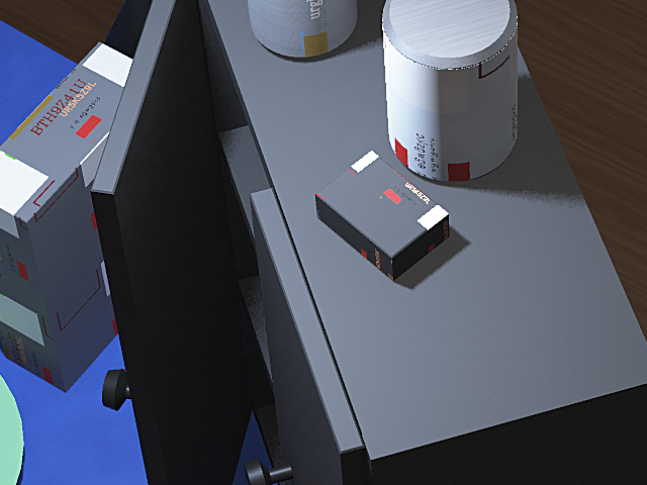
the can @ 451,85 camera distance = 1.58 metres.
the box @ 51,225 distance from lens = 2.06 metres.
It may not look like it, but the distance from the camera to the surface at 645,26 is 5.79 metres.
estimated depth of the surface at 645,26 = 5.79 metres.
